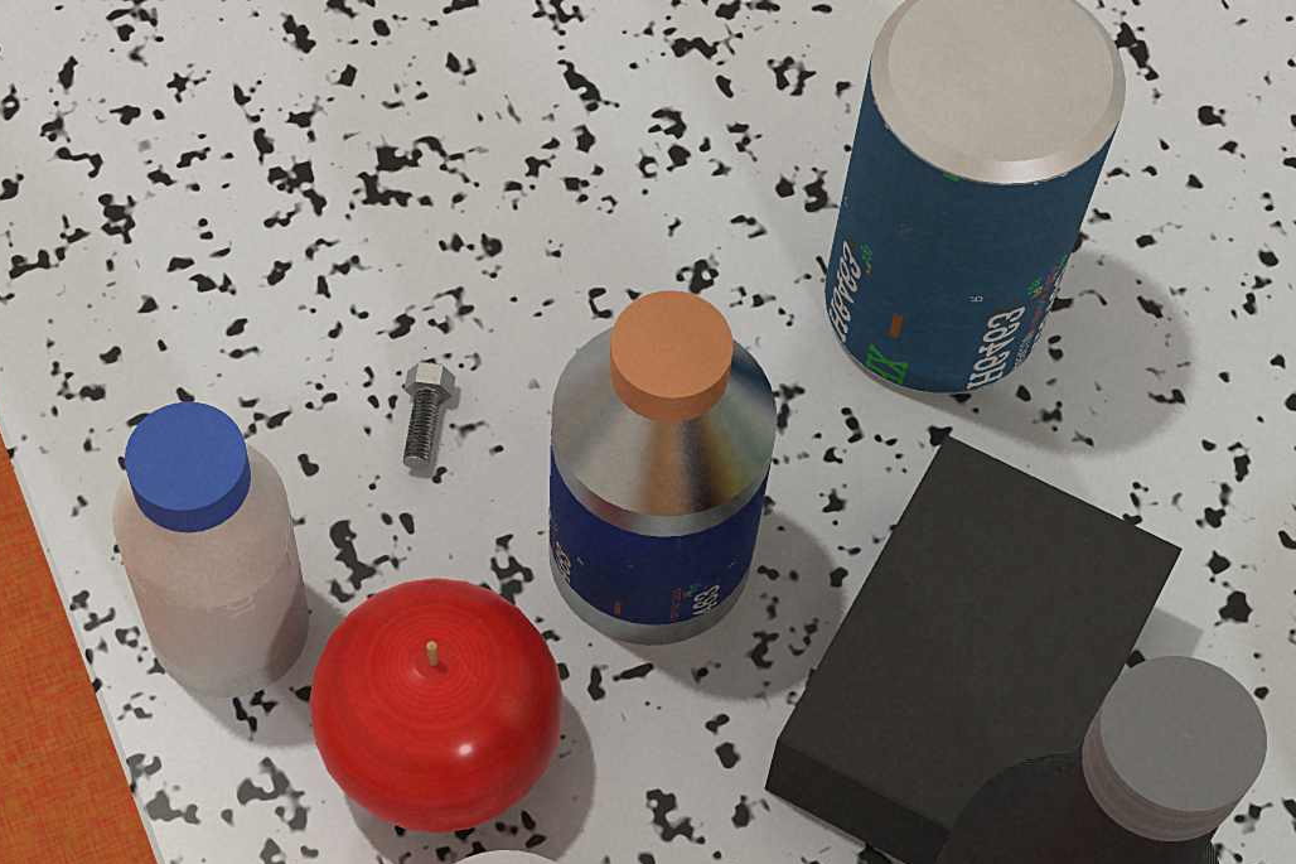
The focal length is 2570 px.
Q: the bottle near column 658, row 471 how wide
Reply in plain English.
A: Measured across, the bottle near column 658, row 471 comes to 55 mm.
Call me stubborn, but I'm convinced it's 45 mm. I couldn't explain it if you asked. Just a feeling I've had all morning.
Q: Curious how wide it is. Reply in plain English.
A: The bottle near column 658, row 471 has a width of 55 mm.
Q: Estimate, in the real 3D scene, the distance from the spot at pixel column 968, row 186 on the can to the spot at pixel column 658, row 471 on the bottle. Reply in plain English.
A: Straight-line distance, the spot at pixel column 968, row 186 on the can to the spot at pixel column 658, row 471 on the bottle: 109 mm.
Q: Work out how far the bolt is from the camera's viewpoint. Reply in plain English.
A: The bolt sits 748 mm from the camera.
